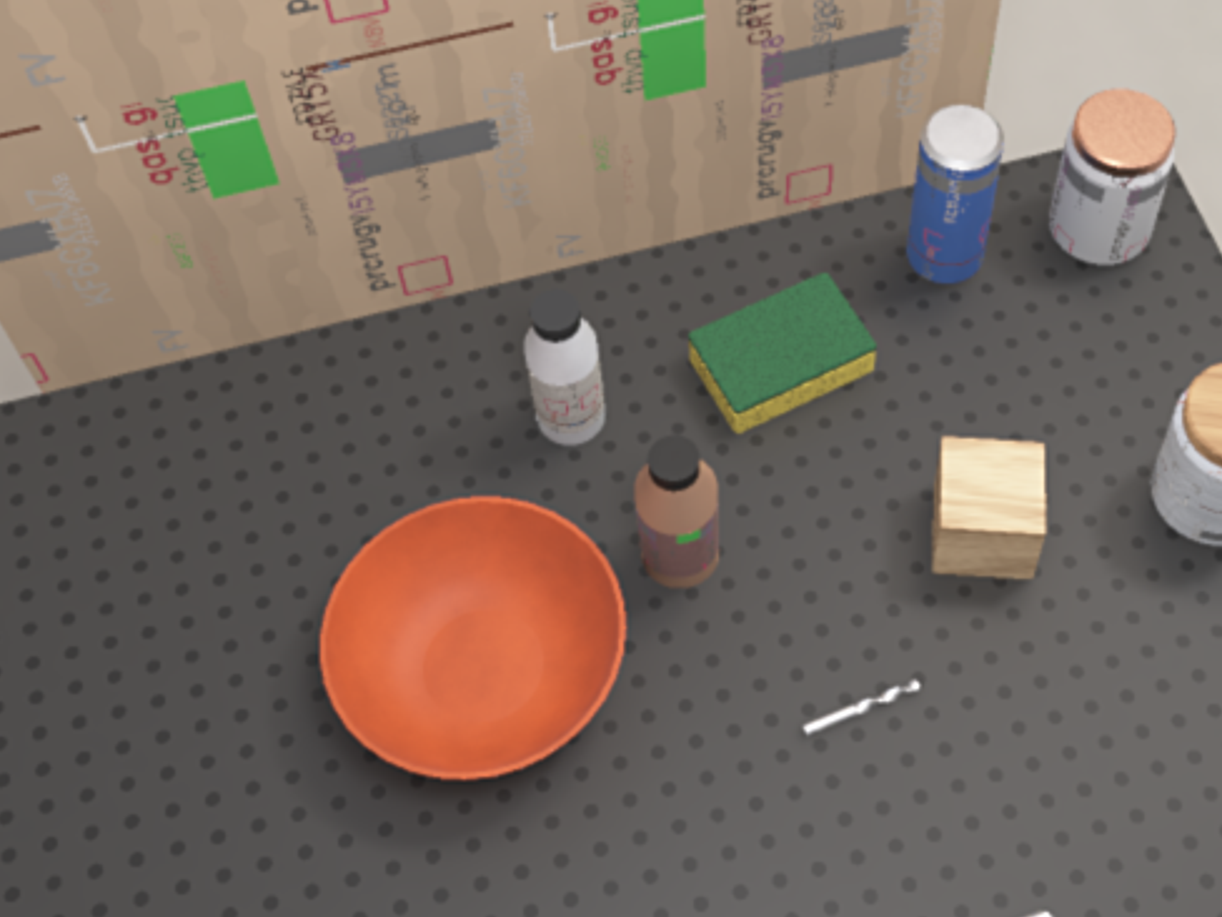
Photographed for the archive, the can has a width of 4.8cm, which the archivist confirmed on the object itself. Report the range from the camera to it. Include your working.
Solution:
Real size = 4.8 cm (from the question)
Opposite edges: (916, 189), (993, 199)
Size in the image = √((993 - 916)² + (199 - 189)²) = 78 px
Focal length ≈ 1890 px
Distance from the camera = focal length · real size / size in the image = 1890 · 4.8 / 78 = 116.3 cm
